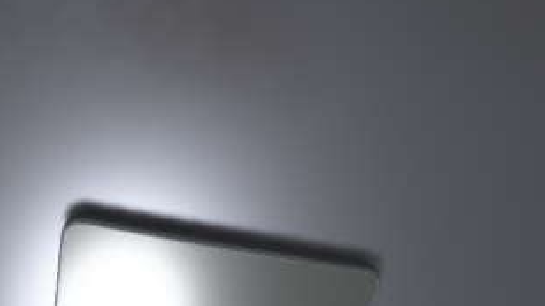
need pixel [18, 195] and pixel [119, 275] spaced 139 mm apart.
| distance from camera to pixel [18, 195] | 238 mm. |
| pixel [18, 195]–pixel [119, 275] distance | 57 mm. |
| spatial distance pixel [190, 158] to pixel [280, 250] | 58 mm. |
